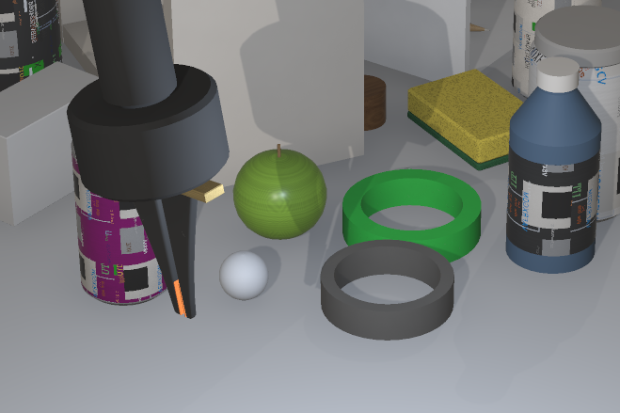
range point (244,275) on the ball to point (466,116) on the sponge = 0.3 metres.
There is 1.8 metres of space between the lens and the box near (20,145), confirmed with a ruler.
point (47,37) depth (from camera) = 1.9 metres.
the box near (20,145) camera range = 1.8 metres.
